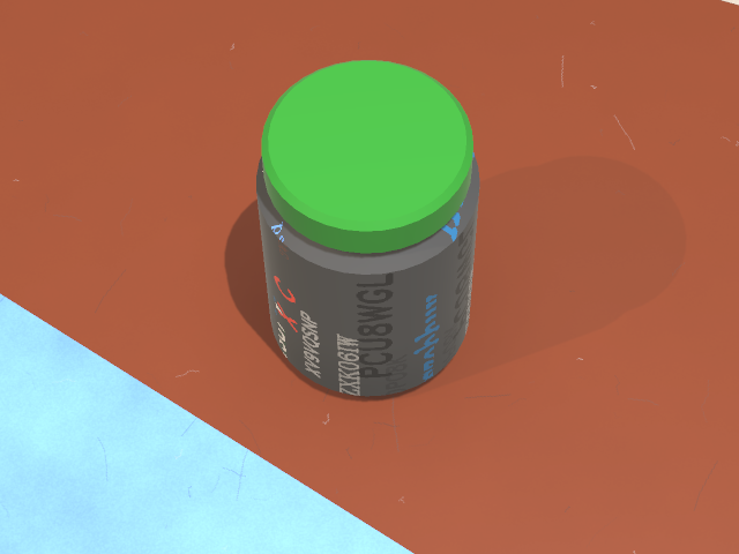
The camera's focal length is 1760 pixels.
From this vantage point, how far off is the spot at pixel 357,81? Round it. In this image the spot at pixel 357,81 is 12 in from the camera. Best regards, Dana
12 in
